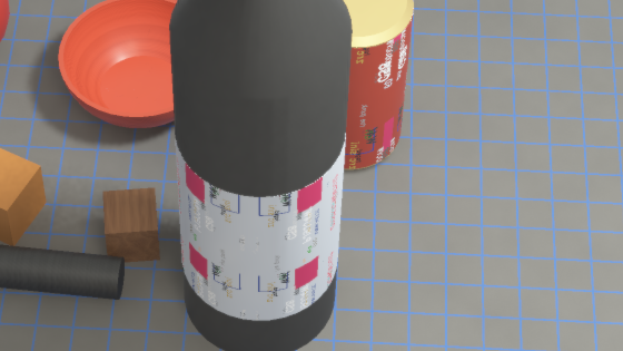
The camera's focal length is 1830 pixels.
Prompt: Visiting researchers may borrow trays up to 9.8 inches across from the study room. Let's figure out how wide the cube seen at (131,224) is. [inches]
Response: 1.2

